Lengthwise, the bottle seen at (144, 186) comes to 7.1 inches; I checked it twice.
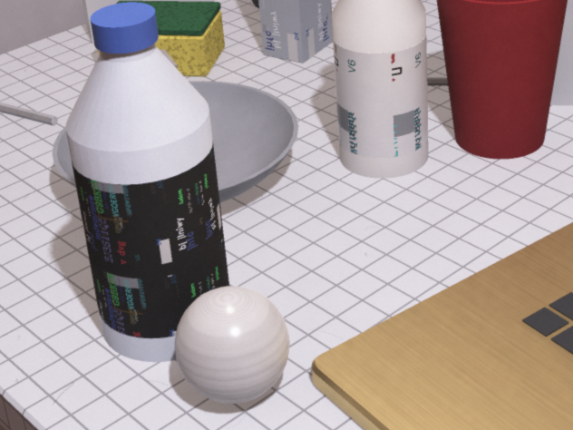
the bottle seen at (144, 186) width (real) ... 2.6 inches
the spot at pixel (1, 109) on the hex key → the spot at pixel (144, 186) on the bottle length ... 13.5 inches
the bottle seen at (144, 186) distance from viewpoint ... 20.6 inches
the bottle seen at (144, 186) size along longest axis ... 7.1 inches
